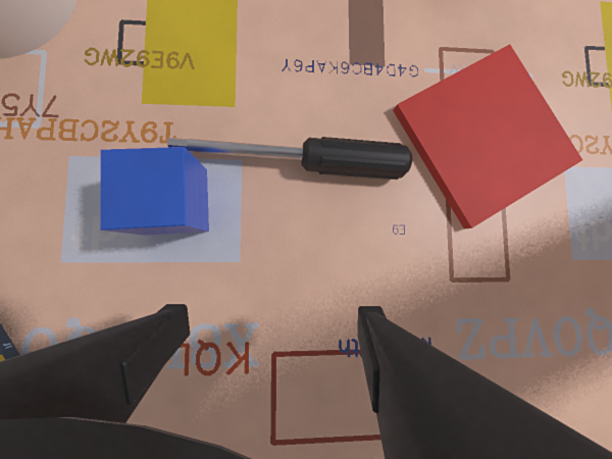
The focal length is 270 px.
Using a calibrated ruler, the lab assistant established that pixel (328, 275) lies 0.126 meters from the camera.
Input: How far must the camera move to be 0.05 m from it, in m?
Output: 0.076 m.
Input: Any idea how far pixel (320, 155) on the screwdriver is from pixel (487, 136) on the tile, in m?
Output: 0.084 m.
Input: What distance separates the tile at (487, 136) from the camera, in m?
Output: 0.13 m.
